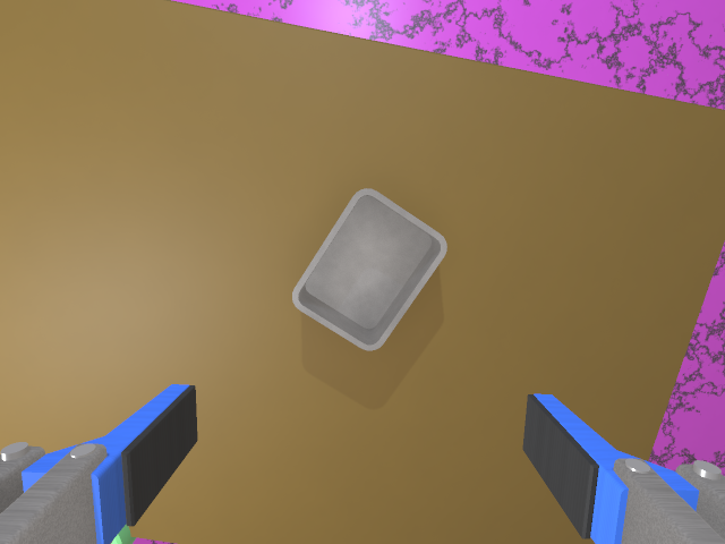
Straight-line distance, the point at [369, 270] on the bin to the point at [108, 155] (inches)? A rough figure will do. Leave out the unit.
12

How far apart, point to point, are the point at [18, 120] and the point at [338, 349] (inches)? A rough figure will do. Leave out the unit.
16

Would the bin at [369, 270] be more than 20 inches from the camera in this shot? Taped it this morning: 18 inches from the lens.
No

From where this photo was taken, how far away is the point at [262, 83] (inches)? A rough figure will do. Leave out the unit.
17

